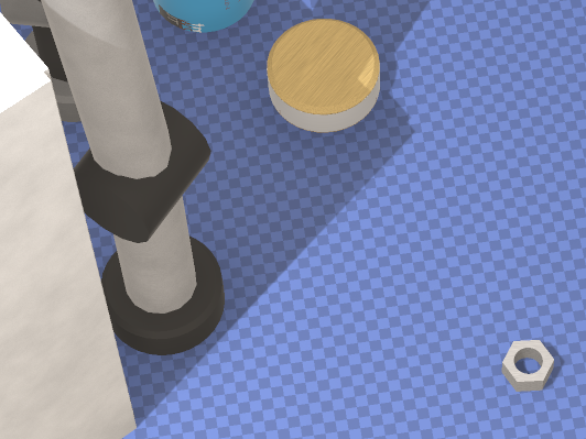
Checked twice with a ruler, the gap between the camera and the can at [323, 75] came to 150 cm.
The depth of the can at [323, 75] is 150 cm.
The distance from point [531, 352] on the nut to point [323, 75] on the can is 22 cm.
